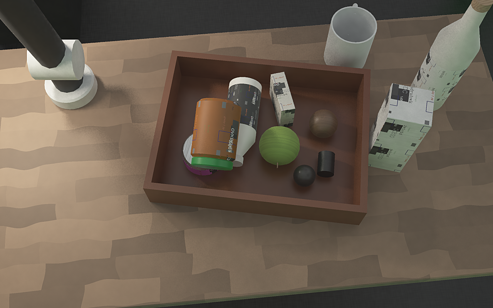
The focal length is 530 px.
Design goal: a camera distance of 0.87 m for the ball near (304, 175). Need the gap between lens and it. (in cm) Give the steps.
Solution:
True size ~ 4.2 cm
Endpoints: (293, 175), (315, 175)
Apparent size = 315 - 293 = 22 px
Depth = focal length * true size / apparent size = 530 * 4.2 / 22 = 101.2 cm
